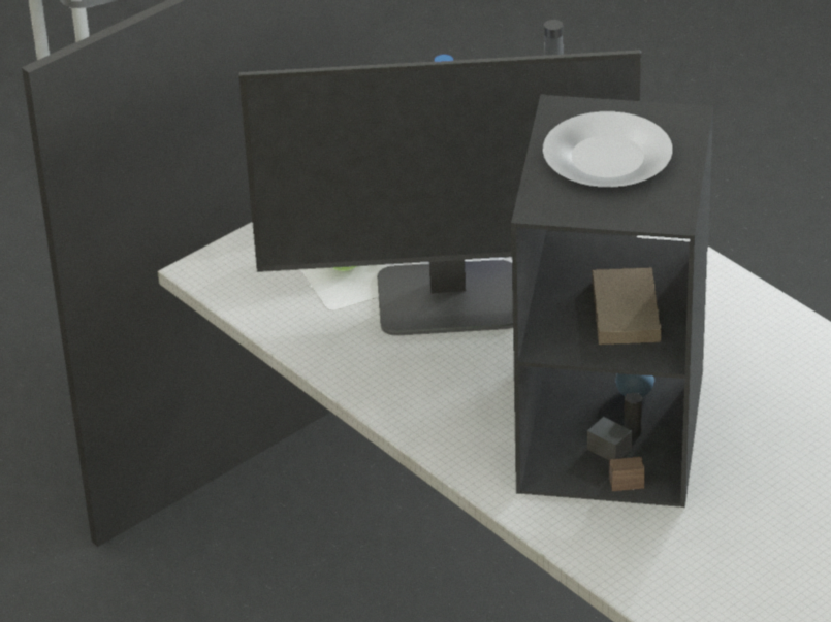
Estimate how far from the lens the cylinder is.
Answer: Maybe 4.1 metres.
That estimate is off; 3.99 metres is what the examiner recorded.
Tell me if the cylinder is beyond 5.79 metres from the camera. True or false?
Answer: False.
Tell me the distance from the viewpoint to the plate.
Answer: 3.76 metres.
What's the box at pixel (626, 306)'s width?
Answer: 0.08 metres wide.
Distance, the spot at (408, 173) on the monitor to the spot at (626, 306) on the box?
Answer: Straight line: 0.46 metres.
